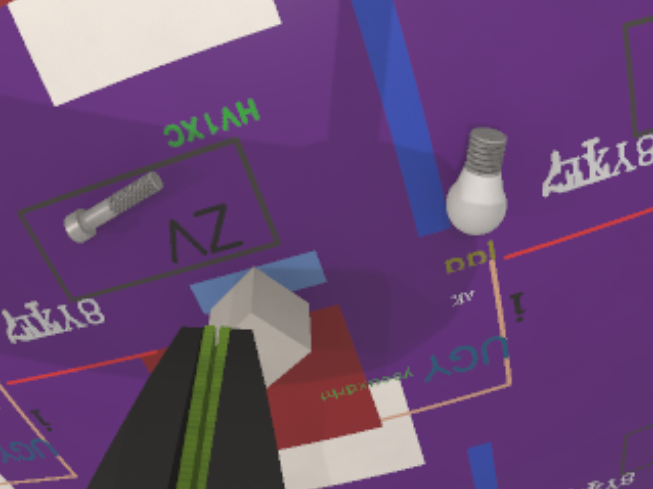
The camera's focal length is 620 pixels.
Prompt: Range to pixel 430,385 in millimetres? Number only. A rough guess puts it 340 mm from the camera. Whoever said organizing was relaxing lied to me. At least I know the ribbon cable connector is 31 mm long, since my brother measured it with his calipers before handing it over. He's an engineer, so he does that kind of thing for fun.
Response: 301

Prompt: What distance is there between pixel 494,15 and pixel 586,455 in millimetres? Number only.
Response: 279

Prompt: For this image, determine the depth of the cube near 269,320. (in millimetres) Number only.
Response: 235

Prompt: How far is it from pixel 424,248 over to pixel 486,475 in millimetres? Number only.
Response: 178

